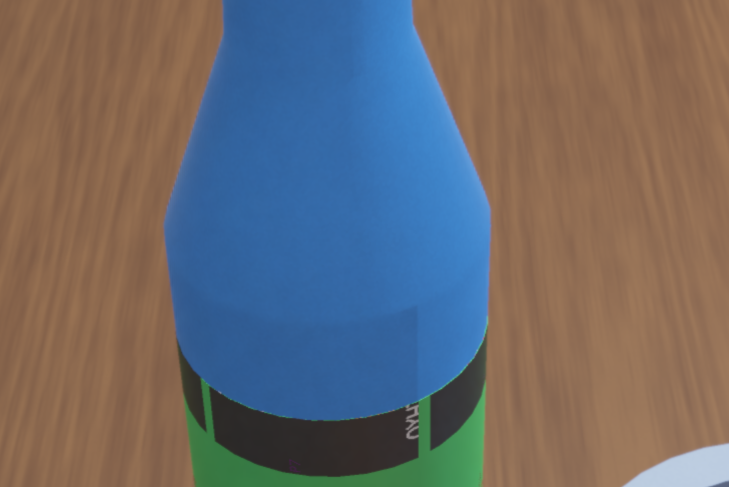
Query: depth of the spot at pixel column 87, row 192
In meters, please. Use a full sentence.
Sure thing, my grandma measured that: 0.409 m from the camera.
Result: The spot at pixel column 87, row 192 has a depth from the camera of 0.409m.
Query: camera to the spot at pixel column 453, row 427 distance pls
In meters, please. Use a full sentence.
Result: The camera is separated from the spot at pixel column 453, row 427 by 0.233m.
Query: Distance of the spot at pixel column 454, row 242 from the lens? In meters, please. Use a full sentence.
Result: Seen from the camera, the spot at pixel column 454, row 242 lies at a depth of 0.216m.
